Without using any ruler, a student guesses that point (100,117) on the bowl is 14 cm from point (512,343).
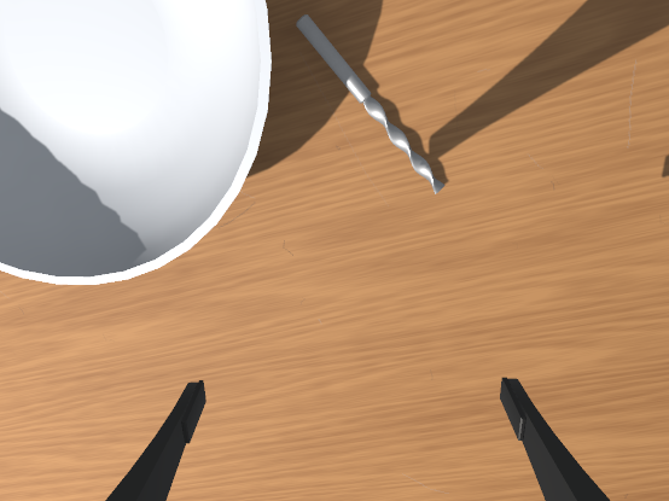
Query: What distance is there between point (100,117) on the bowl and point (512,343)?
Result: About 17.6 cm
